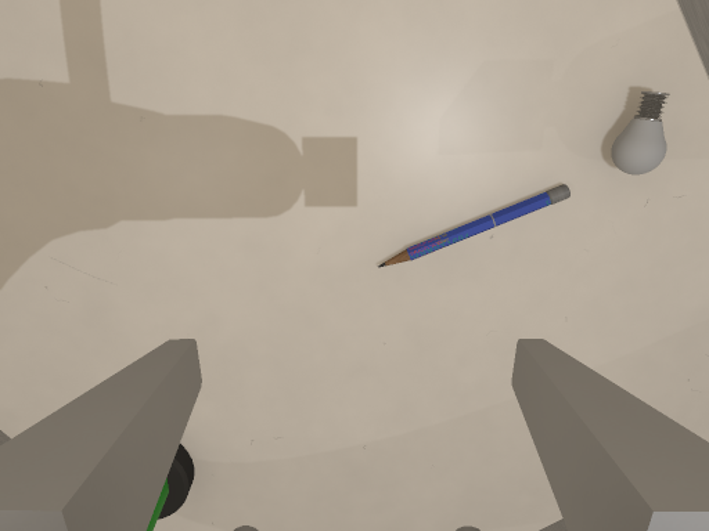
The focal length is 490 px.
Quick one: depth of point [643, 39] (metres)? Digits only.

0.318

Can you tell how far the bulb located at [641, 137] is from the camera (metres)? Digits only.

0.314

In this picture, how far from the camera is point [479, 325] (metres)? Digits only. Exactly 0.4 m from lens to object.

0.4

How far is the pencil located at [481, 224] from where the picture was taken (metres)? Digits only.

0.358

